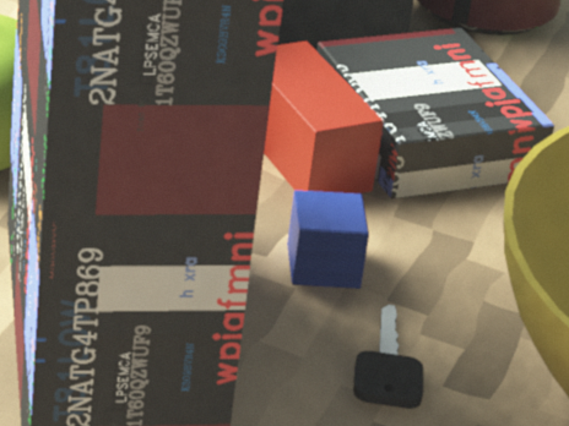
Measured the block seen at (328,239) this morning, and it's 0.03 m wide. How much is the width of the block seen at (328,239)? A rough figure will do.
The answer is 0.03 m.
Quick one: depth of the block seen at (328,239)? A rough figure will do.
0.67 m from the camera.
